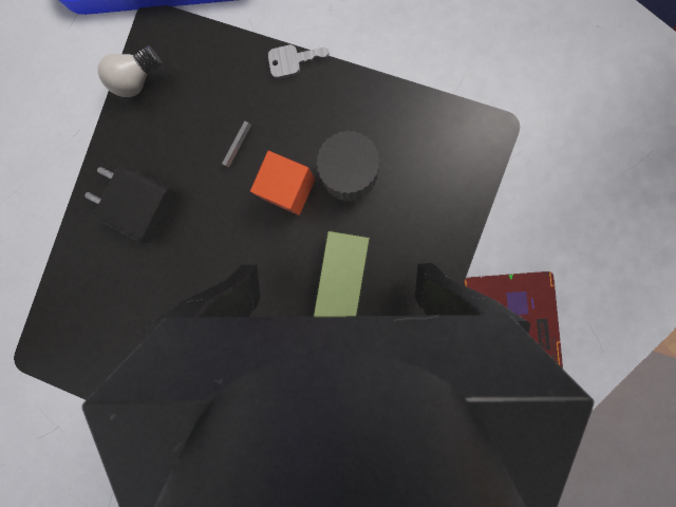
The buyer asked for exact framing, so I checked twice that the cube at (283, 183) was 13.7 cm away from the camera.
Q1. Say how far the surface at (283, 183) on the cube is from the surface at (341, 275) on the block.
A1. 4.8 cm.

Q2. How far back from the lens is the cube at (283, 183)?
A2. 13.7 cm.

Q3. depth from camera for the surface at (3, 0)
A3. 17.3 cm.

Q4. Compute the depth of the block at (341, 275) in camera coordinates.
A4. 14.1 cm.

